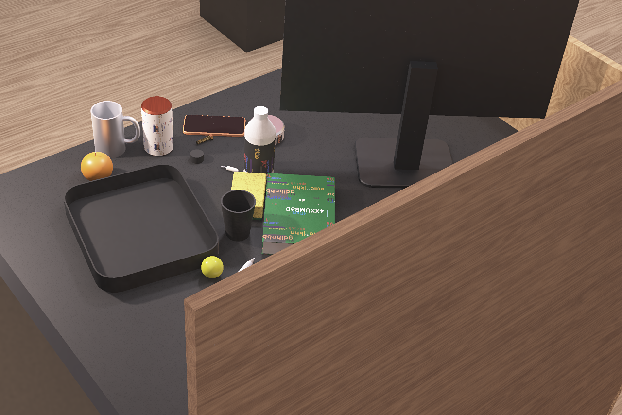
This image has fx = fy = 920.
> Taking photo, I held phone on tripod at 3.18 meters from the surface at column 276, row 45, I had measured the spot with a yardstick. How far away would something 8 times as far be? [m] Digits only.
25.44
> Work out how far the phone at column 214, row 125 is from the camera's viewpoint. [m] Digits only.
1.69
